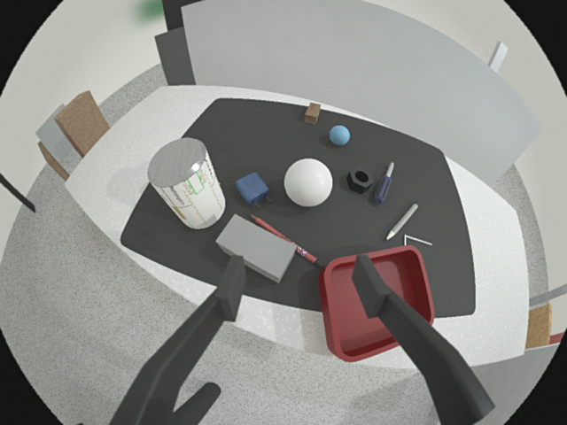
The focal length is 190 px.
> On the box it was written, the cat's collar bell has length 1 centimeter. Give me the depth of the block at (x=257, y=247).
Measured from the camera, the block at (x=257, y=247) is 20.5 centimeters away.
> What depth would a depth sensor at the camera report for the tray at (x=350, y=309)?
The depth of the tray at (x=350, y=309) is 20.9 centimeters.
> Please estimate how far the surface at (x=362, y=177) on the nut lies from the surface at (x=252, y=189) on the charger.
The segment joining the surface at (x=362, y=177) on the nut and the surface at (x=252, y=189) on the charger has a length of 18.6 centimeters.
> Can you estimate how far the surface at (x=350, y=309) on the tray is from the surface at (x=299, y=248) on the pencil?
A string stretched from the surface at (x=299, y=248) on the pencil to the surface at (x=350, y=309) on the tray would measure 10.5 centimeters.
